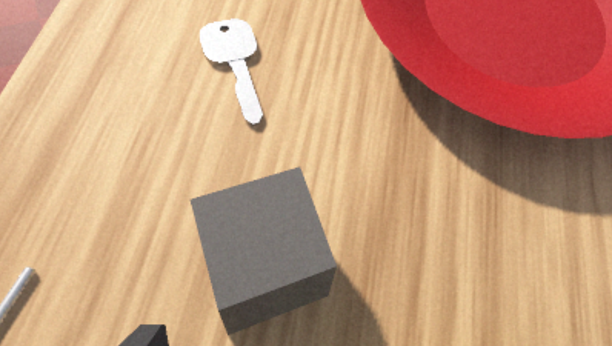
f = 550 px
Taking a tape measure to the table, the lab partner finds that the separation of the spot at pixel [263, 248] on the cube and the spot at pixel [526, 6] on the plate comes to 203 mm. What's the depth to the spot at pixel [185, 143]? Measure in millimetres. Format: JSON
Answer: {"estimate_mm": 245}
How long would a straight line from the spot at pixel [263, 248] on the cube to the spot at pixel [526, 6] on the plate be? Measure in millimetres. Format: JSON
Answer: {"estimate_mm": 203}
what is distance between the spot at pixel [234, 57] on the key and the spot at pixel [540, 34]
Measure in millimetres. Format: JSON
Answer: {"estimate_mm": 161}
